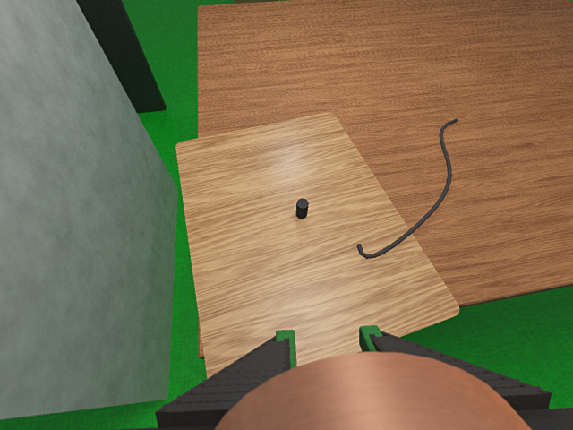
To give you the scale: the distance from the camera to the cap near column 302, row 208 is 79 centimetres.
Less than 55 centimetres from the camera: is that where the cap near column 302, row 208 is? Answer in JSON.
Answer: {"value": false}
